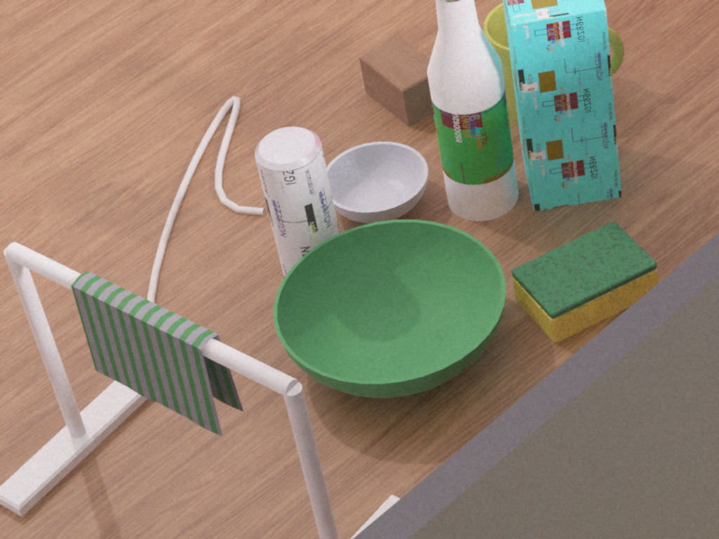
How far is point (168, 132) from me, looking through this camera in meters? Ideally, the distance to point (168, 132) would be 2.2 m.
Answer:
1.86 m
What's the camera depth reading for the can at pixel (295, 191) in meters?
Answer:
1.6 m
